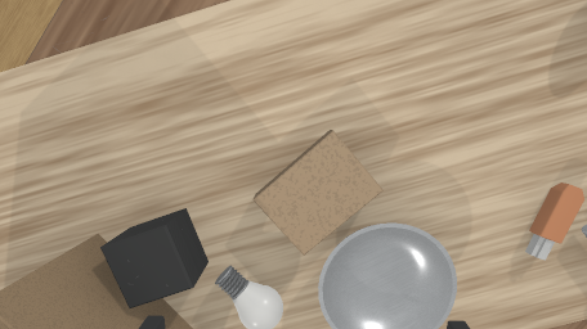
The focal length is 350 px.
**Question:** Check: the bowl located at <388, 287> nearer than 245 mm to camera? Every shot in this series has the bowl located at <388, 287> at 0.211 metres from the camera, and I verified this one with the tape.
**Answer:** yes

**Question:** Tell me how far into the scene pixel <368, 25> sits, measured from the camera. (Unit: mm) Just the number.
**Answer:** 196

